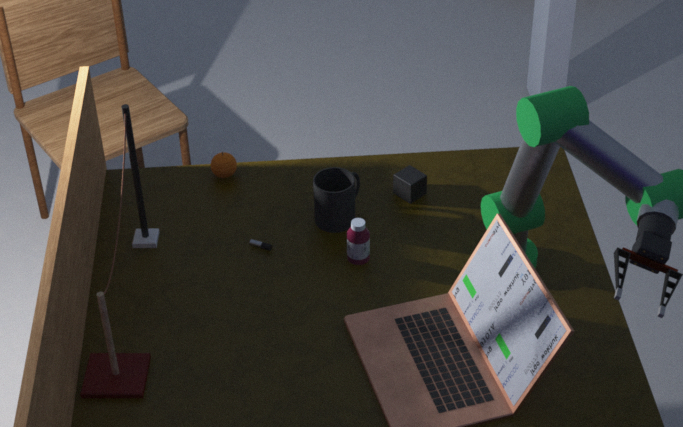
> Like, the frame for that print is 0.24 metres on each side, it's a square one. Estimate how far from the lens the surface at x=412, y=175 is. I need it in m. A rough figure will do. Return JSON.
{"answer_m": 2.7}
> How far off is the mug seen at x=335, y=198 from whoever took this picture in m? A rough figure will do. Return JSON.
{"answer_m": 2.6}
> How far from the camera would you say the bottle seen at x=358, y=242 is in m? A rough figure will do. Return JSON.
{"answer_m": 2.5}
